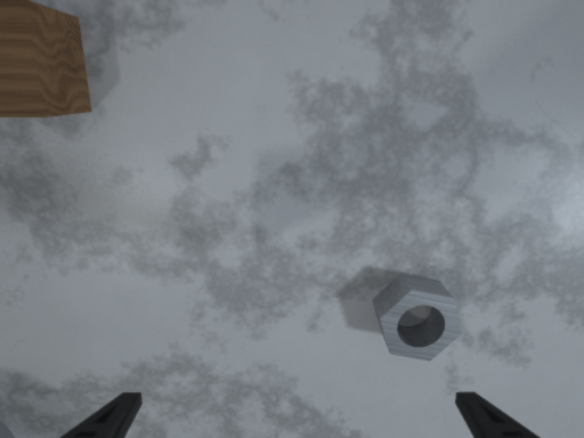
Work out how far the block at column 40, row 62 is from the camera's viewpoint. Roughly 158 mm from the viewpoint.
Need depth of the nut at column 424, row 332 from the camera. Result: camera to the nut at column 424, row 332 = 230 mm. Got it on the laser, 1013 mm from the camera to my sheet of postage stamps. 230 mm.
